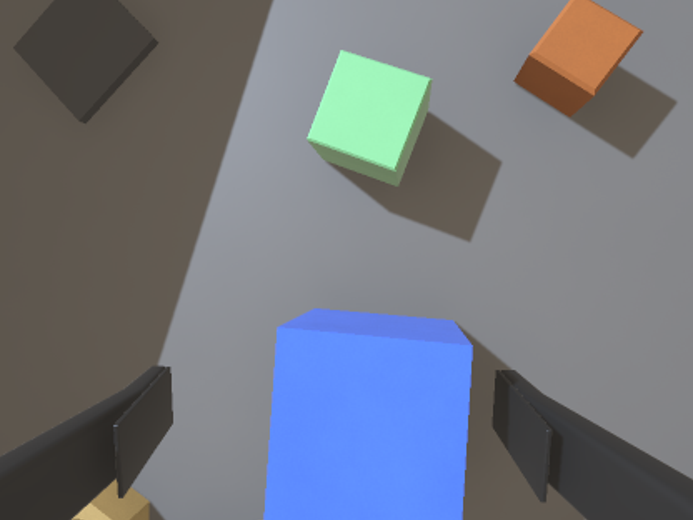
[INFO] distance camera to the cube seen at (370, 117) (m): 0.155
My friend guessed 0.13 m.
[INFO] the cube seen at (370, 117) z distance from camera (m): 0.155
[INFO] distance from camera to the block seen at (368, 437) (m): 0.133
